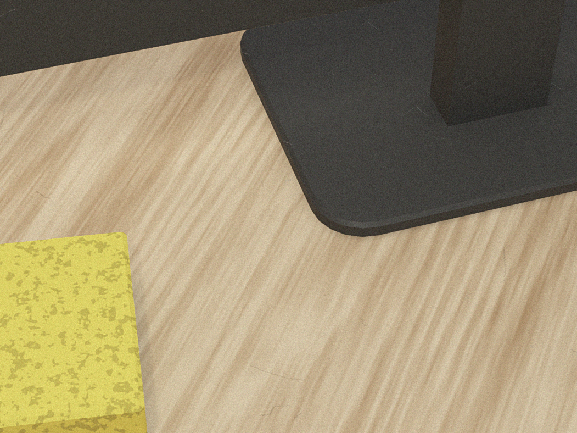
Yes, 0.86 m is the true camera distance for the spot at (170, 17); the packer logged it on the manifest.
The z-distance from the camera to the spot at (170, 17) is 0.86 m.
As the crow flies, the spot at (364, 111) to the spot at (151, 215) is 0.16 m.
